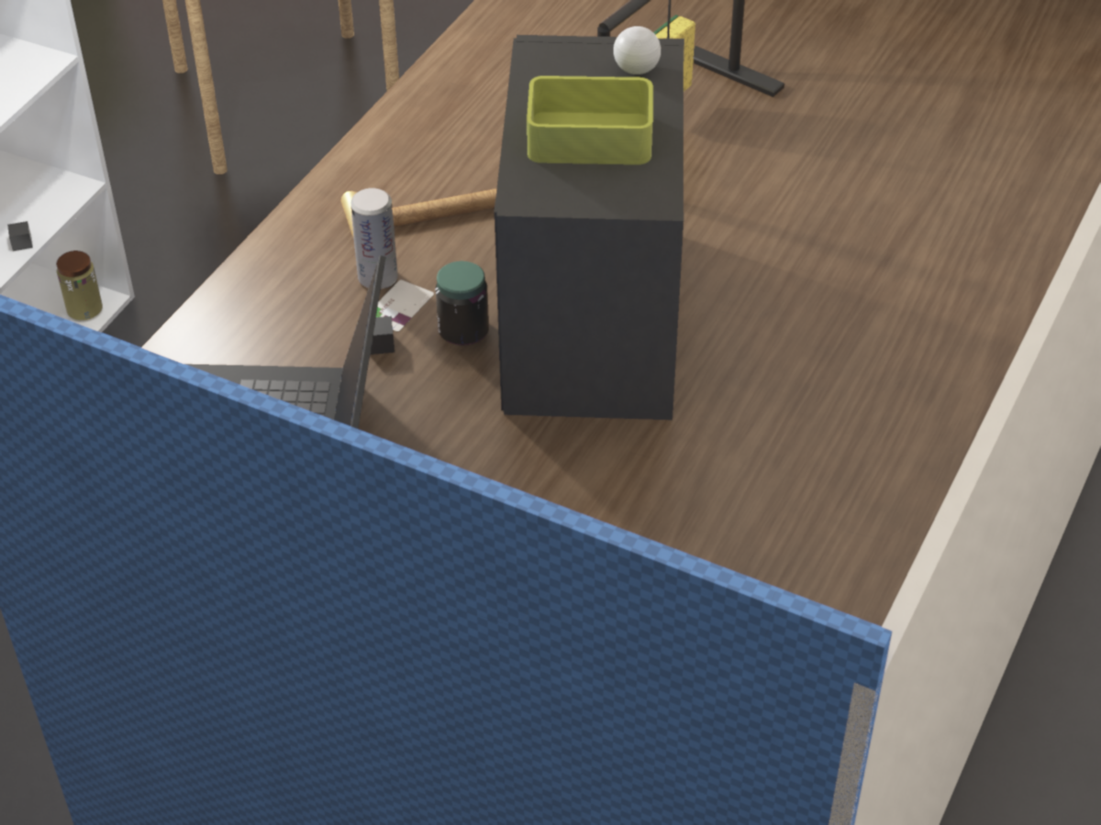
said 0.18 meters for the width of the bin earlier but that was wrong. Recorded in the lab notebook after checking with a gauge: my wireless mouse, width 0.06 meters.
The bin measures 0.15 meters across.
